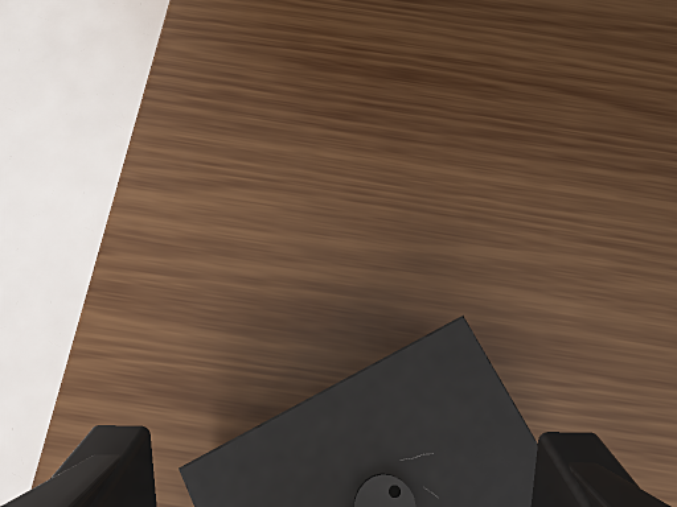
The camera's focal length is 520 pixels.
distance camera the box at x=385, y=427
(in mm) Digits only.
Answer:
180
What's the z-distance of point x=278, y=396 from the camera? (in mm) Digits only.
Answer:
238
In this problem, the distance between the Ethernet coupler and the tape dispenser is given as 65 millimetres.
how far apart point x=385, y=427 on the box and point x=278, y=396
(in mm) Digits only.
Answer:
73
